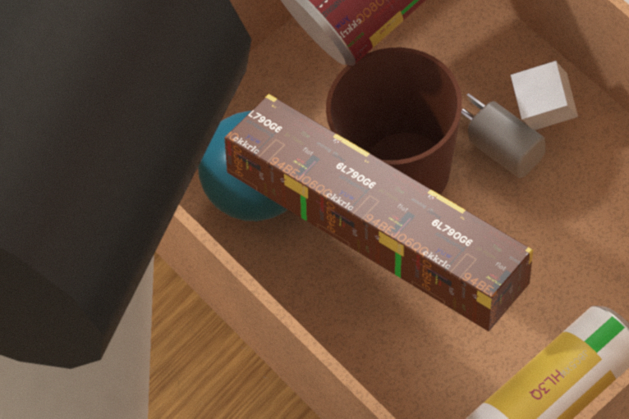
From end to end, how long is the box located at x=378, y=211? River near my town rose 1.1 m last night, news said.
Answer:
0.21 m.
